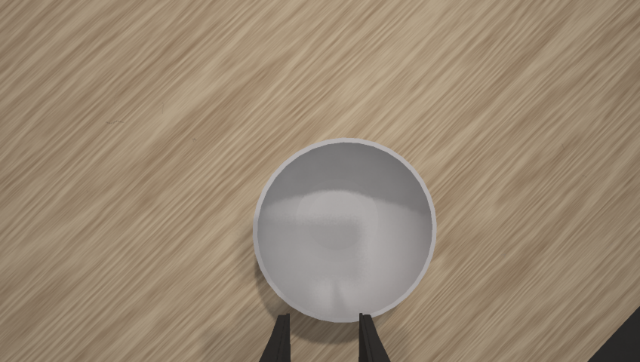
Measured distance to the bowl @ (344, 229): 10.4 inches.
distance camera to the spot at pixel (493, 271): 11.1 inches
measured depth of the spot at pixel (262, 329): 10.4 inches
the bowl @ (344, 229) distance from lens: 10.4 inches
